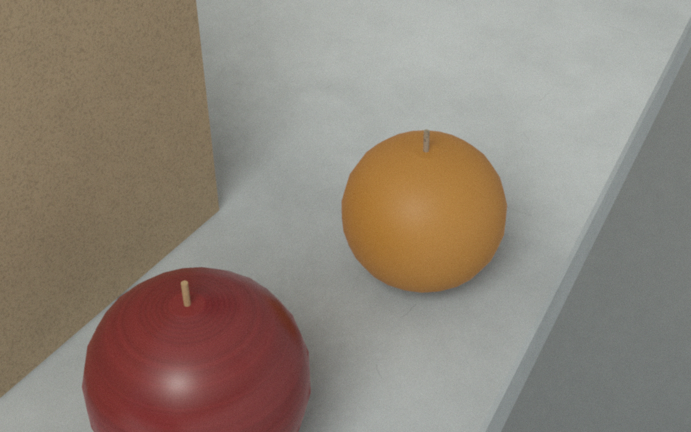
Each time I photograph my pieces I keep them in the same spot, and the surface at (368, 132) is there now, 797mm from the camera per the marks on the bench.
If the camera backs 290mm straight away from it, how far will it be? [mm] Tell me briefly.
It works out to 1087mm.
